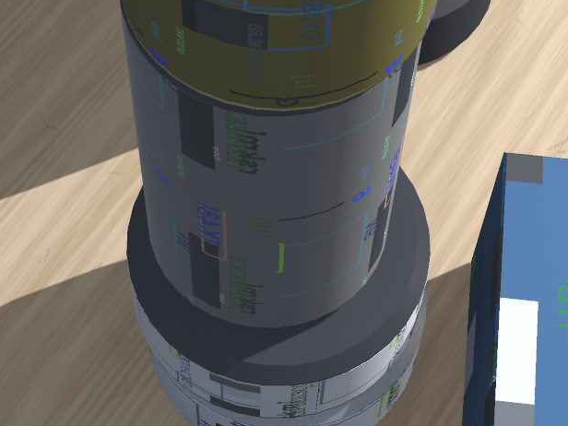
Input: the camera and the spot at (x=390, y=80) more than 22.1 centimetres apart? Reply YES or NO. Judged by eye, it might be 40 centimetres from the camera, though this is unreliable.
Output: YES
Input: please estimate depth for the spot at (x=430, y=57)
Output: 54.1 centimetres
